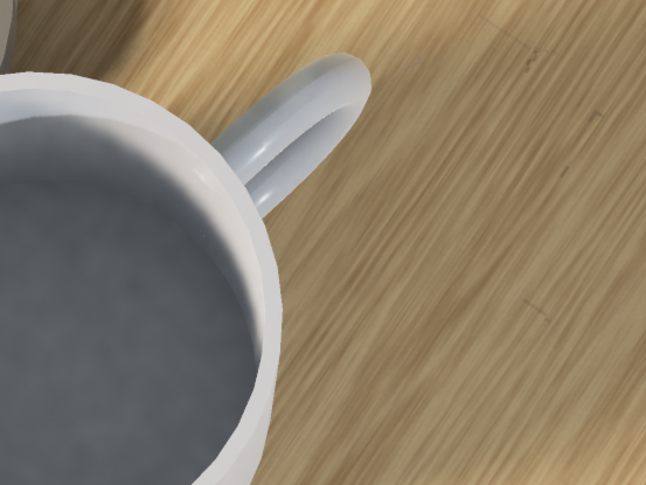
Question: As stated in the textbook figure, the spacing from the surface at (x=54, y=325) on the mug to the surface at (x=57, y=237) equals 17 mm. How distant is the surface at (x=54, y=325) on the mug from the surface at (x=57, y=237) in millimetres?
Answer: 17 mm

